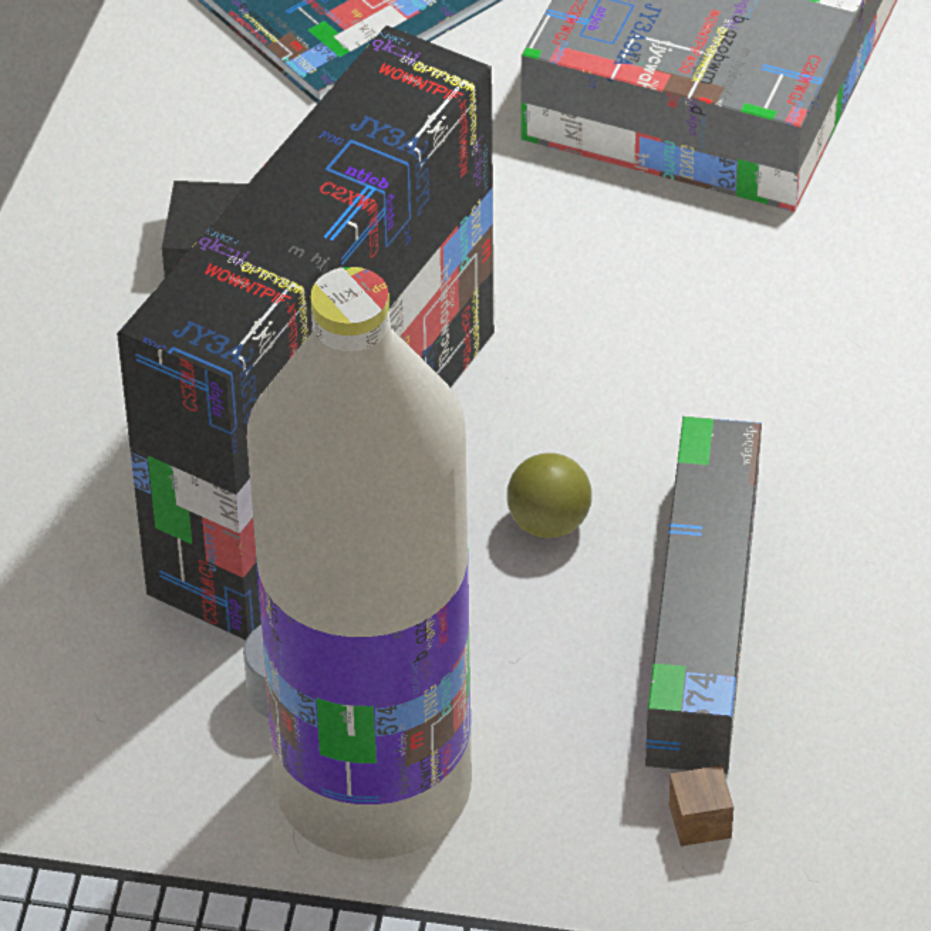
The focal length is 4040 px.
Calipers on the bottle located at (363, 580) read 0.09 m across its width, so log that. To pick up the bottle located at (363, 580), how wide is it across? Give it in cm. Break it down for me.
Actual span ≈ 9.0 cm, as given
No estimate is needed, so the answer is 9.0 cm.
